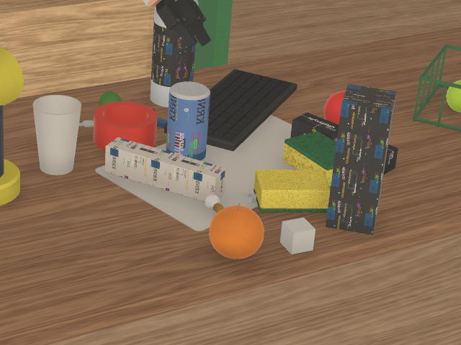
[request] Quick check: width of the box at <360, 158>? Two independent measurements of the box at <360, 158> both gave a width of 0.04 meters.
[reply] 0.04 meters
